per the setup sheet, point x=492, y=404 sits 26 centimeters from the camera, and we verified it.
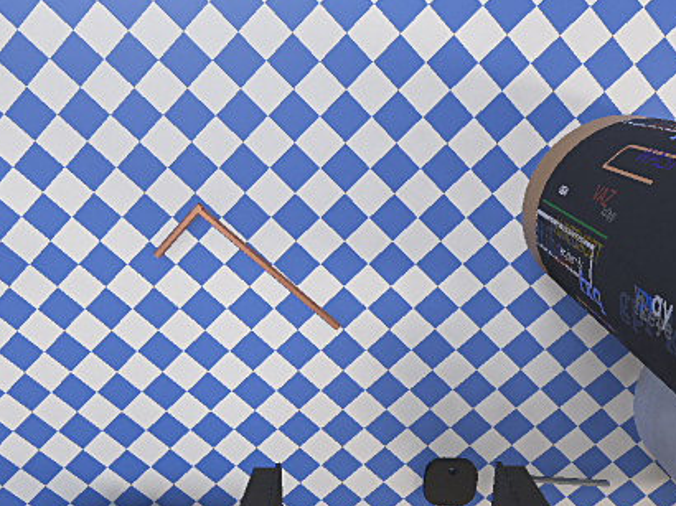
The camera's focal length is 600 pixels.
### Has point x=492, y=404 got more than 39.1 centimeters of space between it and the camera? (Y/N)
N

